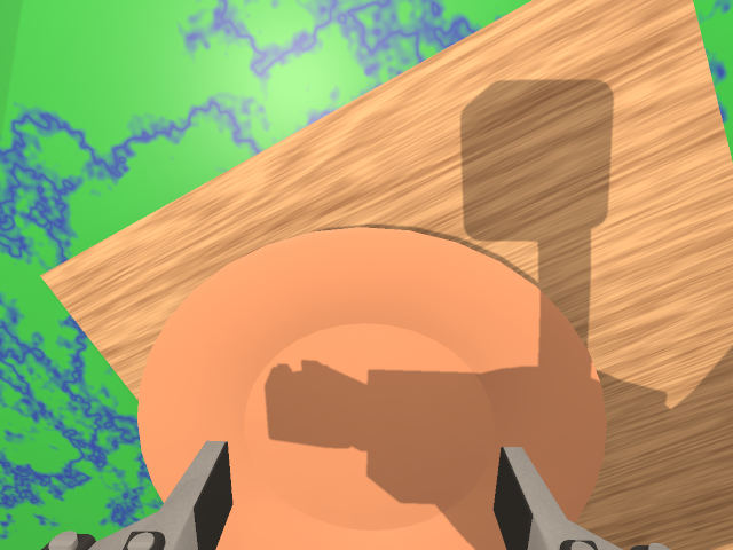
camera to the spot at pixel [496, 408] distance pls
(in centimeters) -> About 18.9 centimetres.
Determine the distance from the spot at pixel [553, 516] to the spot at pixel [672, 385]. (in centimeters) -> About 12.9 centimetres.
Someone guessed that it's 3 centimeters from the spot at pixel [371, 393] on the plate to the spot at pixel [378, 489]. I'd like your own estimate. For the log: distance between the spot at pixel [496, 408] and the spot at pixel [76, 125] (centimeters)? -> About 20.3 centimetres.
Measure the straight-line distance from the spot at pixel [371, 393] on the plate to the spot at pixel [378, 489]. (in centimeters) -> About 5.4 centimetres.
